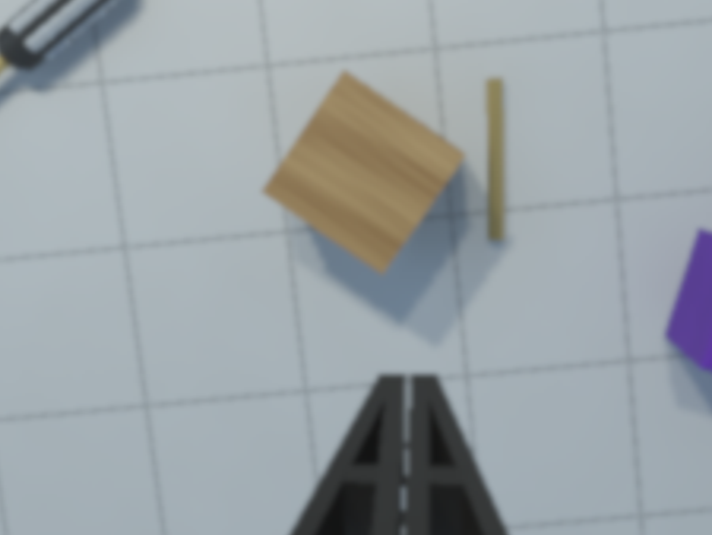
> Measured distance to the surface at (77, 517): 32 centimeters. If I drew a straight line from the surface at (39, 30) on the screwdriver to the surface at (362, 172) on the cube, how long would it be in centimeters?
about 12.4 centimeters
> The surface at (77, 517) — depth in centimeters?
32 centimeters
